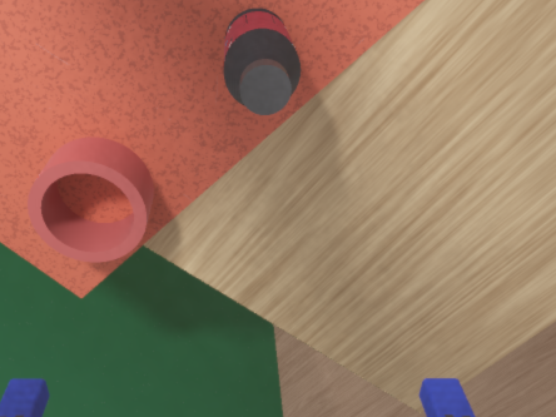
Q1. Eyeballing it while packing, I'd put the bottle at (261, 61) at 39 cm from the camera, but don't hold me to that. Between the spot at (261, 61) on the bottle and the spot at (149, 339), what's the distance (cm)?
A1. Just about 58.5 cm.

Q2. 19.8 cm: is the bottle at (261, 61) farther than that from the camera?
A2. yep

